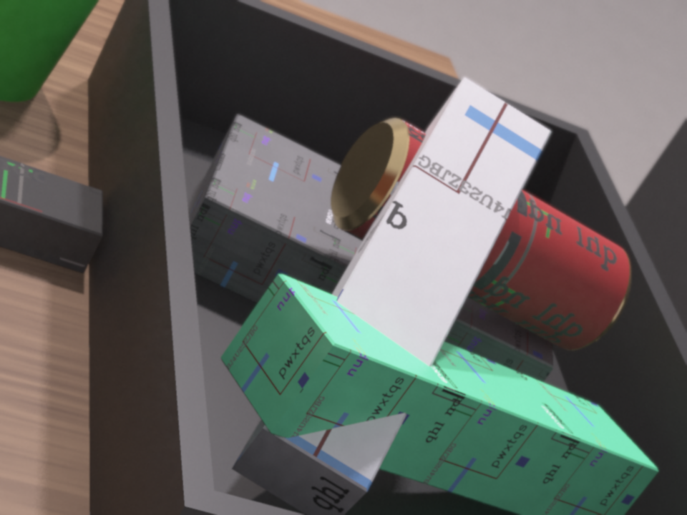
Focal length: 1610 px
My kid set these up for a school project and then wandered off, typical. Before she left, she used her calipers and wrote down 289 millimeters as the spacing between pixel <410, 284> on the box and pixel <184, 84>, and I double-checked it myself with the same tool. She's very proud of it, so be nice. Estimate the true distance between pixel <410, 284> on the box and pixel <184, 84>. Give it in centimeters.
28.9 cm
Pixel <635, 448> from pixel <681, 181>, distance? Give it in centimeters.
about 56.4 cm
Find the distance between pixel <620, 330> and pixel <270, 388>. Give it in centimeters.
about 29.1 cm
